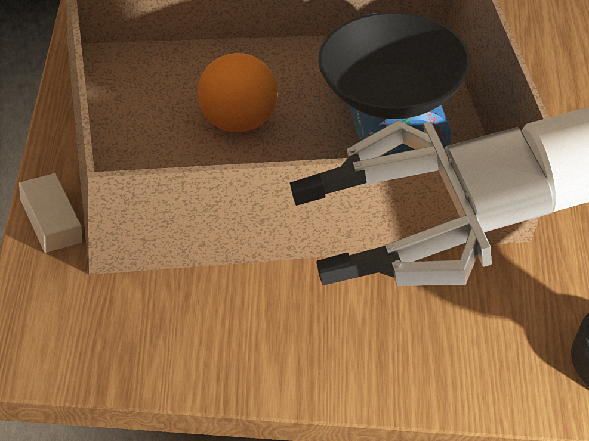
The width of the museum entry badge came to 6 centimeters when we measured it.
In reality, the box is 3.6 centimeters wide.
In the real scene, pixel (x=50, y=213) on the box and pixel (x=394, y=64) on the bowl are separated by 33.9 centimeters, point to point.
